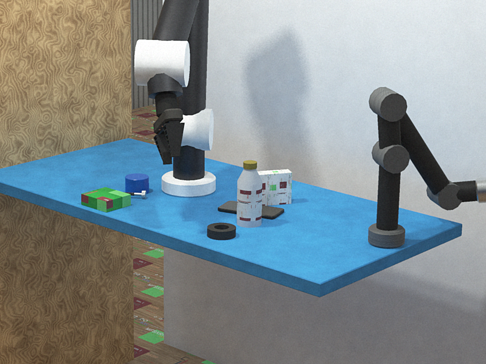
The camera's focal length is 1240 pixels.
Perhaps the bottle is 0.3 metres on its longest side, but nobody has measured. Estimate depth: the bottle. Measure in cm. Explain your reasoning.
True size ≈ 14.7 cm
Opposite edges: (249, 227), (250, 160)
Apparent size = √((250 − 249)² + (227 − 160)²) = 67 px
Distance = focal length × true size ÷ apparent size = 1240 × 14.7 ÷ 67 = 272.1 cm
